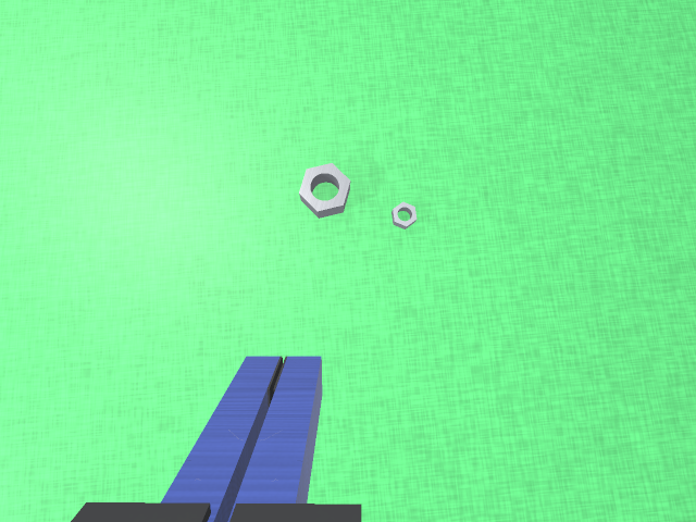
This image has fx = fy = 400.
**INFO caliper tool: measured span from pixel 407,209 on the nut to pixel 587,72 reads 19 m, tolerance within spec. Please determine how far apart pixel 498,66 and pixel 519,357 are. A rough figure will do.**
About 22 cm, straight-line.

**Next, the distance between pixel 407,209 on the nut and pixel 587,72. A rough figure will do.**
I think there's been a mix-up: it looks like 19 cm, not 19 m.

